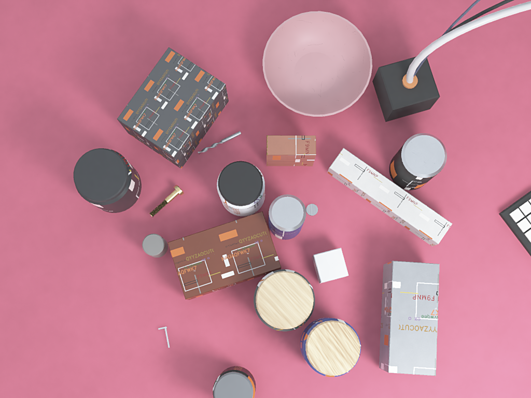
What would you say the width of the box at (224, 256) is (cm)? 9.1
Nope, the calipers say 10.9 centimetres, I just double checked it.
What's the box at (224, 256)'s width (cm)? 10.9
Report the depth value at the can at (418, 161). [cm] 131.5
